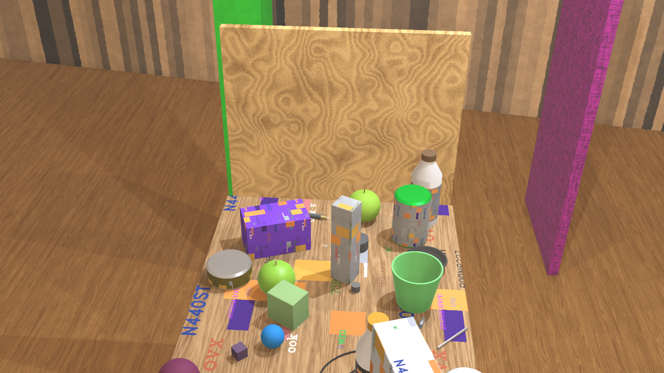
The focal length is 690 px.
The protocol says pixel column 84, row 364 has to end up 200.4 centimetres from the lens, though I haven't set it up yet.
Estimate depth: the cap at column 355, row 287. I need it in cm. 128.1
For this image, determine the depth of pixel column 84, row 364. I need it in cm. 231.9
